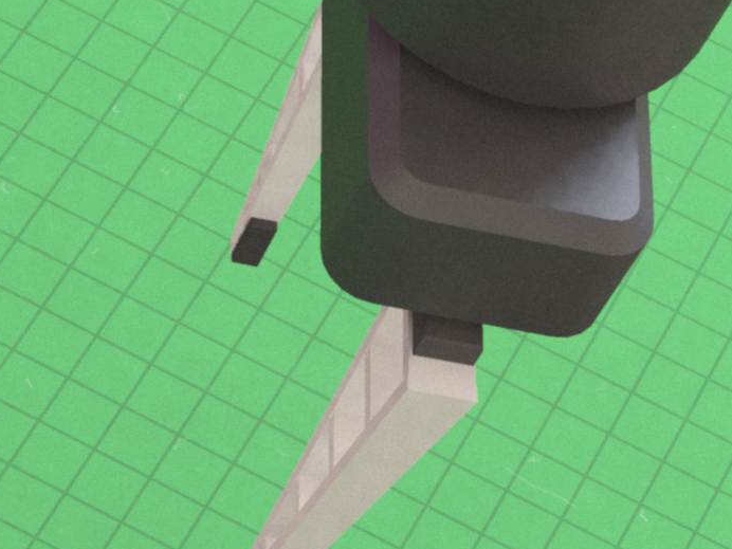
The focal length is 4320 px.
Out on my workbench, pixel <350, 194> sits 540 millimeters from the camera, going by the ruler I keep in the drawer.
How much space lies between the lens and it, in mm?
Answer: 540 millimeters
